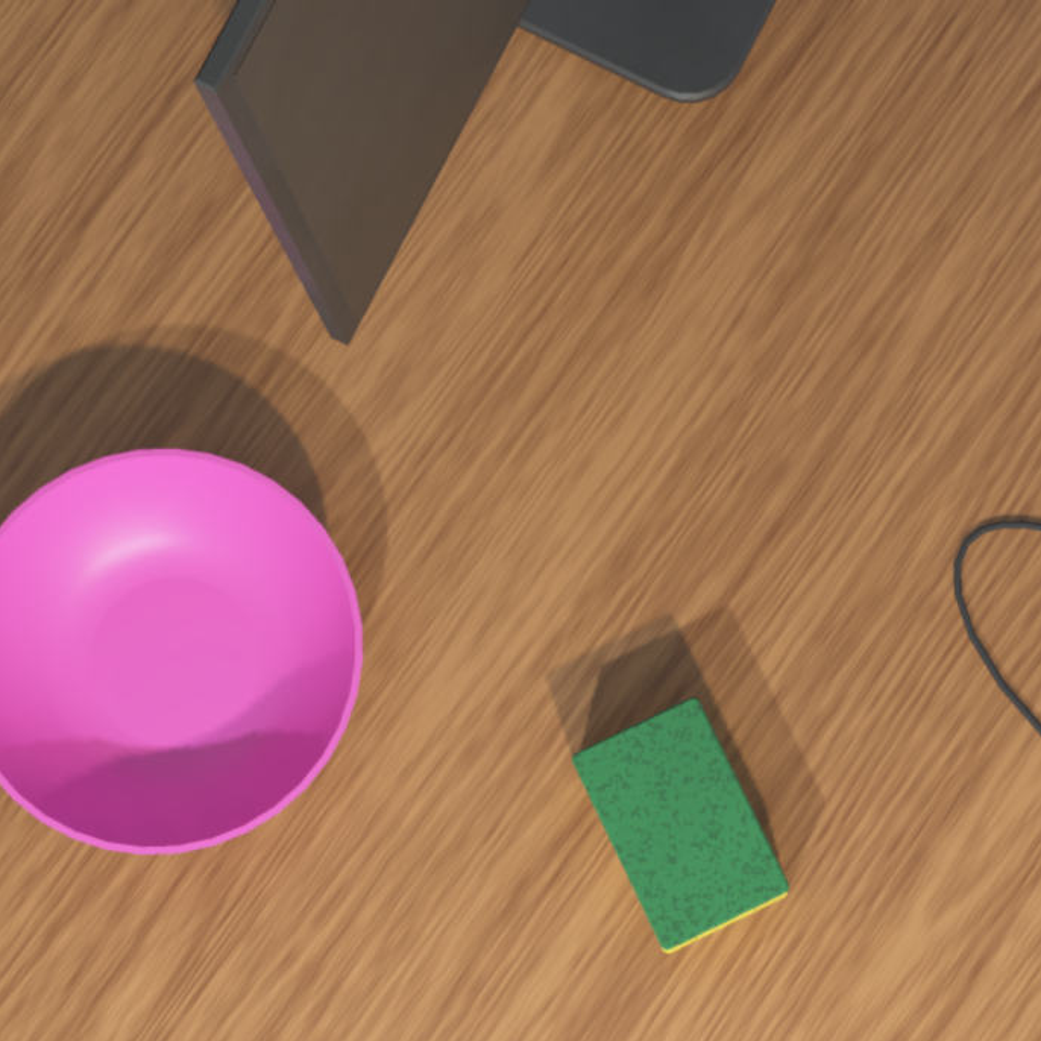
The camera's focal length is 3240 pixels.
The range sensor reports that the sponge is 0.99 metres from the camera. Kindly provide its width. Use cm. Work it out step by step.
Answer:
Depth ~ 99.0 cm (your figure)
Edge pixels: (618, 855), (743, 794)
Apparent size = sqrt((743 - 618)**2 + (855 - 794)**2) = 139 px
Actual size = depth * apparent size / focal length = 99.0 * 139 / 3240 = 4.2 cm
